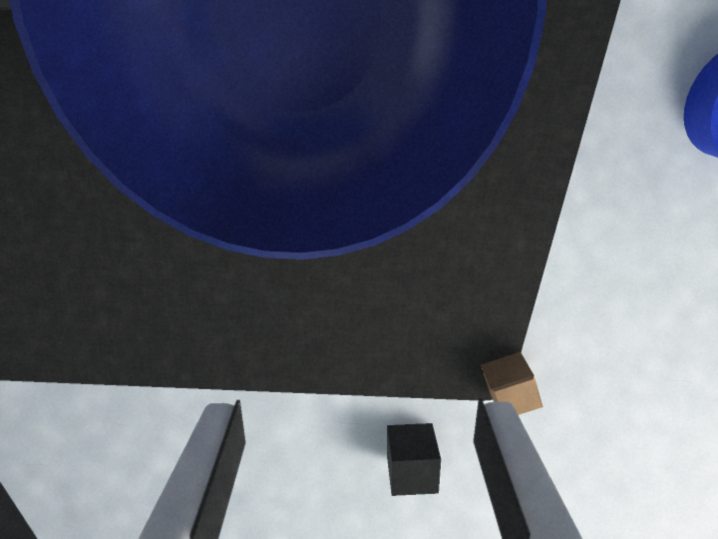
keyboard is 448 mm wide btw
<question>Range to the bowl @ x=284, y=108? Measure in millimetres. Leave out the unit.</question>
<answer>220</answer>
